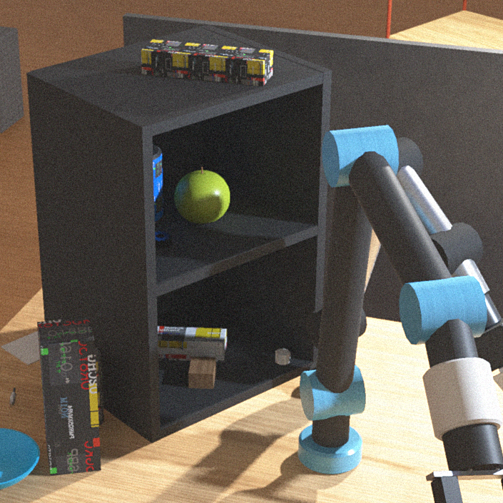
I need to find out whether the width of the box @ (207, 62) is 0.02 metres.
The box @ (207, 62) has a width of 0.05 metres.
